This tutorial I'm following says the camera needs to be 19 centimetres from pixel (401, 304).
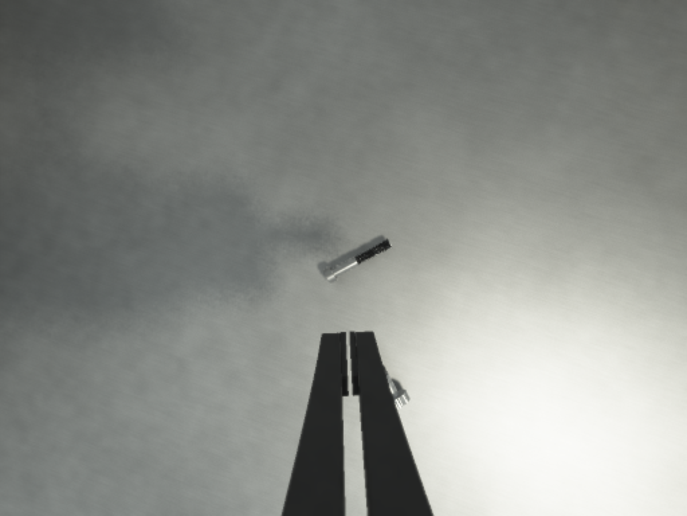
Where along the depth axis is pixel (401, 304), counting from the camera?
It's 22 centimetres away.
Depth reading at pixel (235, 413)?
Pixel (235, 413) sits about 22.4 centimetres away.
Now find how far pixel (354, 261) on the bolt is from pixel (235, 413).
About 10.8 centimetres.
